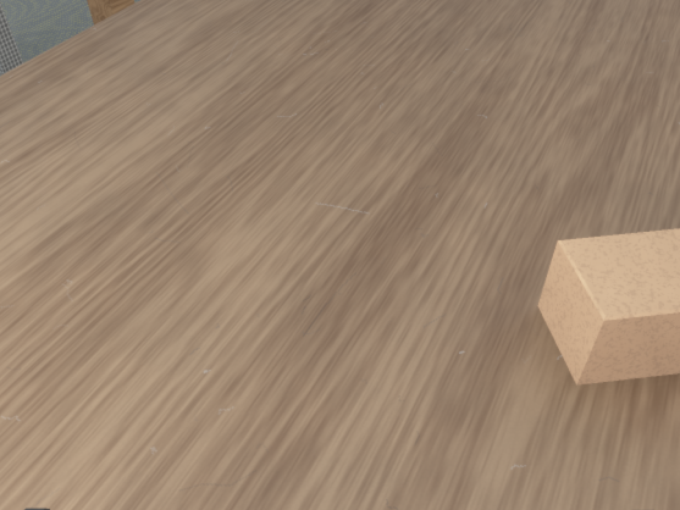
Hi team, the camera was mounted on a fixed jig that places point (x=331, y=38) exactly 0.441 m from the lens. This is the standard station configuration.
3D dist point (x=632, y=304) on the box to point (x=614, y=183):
0.126 m.
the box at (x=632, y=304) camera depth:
0.203 m.
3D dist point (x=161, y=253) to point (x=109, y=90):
0.166 m.
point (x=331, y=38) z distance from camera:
0.441 m.
